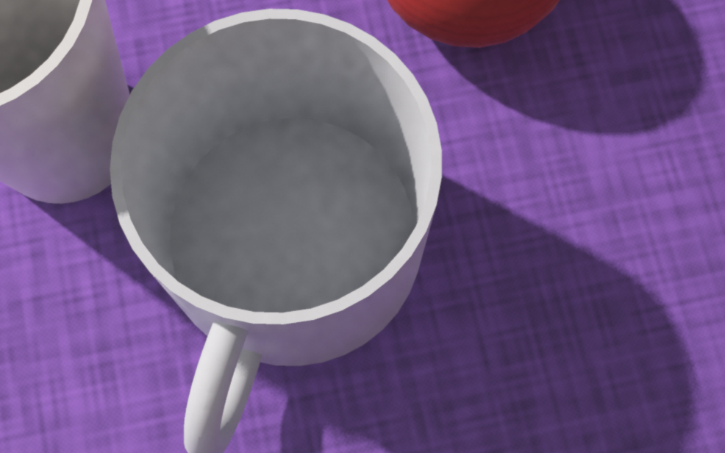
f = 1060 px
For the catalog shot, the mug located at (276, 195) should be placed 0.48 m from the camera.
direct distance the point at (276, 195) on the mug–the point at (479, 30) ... 0.09 m
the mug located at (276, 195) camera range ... 0.371 m
